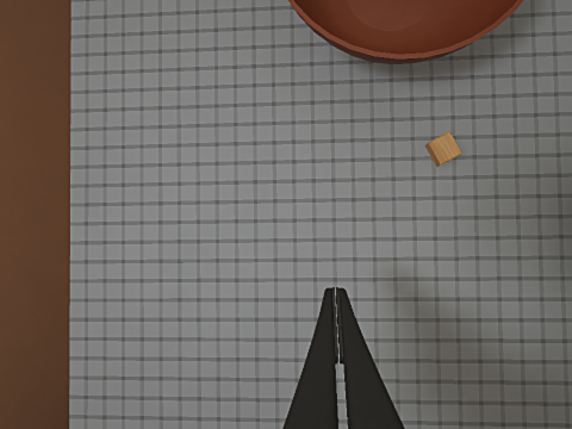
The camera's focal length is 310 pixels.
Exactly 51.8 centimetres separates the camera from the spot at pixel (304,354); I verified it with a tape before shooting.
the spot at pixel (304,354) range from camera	51.8 centimetres
